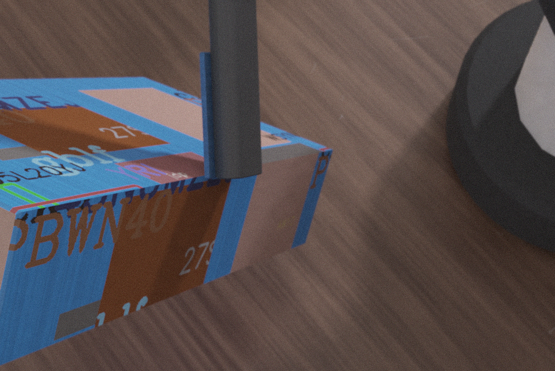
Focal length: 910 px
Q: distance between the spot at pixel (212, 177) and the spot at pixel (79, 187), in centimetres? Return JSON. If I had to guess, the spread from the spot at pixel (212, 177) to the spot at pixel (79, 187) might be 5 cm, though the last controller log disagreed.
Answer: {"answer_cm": 4.9}
